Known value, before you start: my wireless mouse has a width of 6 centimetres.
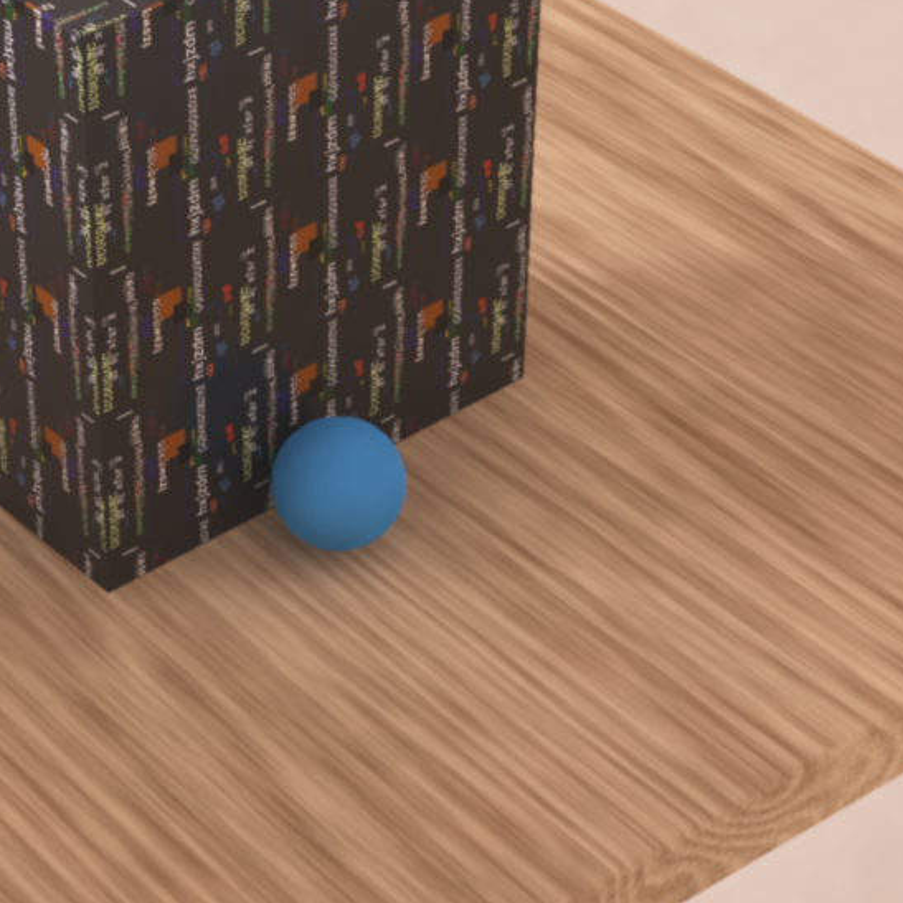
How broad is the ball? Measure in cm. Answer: 4.2 cm
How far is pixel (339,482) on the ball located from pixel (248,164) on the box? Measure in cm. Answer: 10.8 cm
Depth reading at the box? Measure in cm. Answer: 99.6 cm
